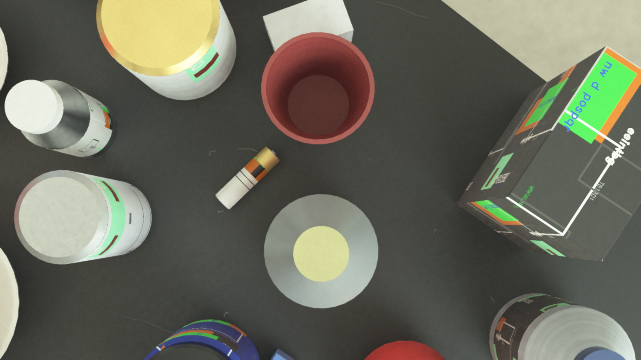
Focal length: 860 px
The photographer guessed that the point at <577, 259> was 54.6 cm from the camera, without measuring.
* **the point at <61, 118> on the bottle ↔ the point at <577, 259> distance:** 36.4 cm
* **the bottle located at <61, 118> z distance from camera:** 51.3 cm
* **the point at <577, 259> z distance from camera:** 61.5 cm
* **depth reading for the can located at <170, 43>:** 51.1 cm
